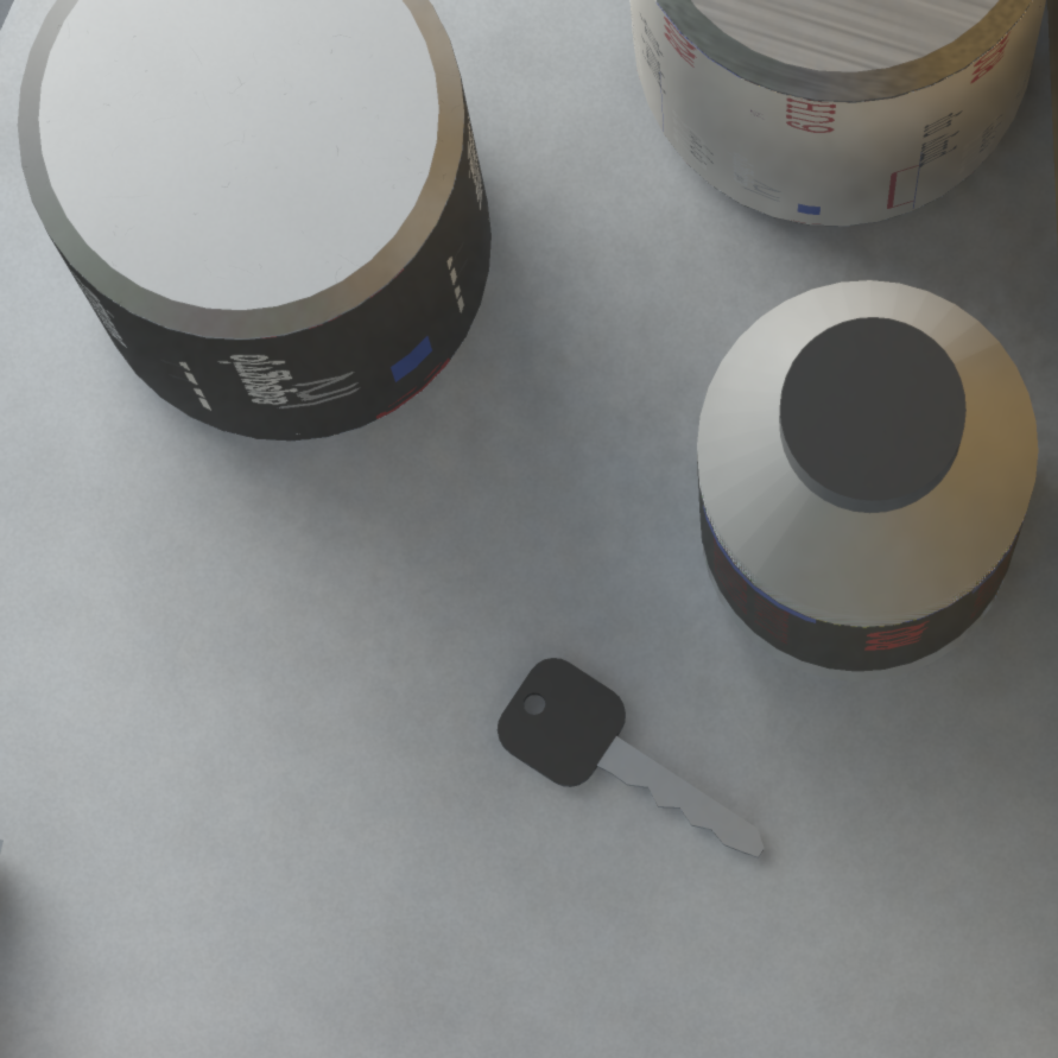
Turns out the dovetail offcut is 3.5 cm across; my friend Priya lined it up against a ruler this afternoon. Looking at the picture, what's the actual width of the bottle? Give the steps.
Depth ≈ 94.2 cm
Edges: (698, 480), (1034, 480)
Span in pixels = 1034 − 698 = 336 px
Focal length ≈ 5650 px
Physical span = depth × span in pixels ÷ focal length = 94.2 × 336 ÷ 5650 = 5.6 cm
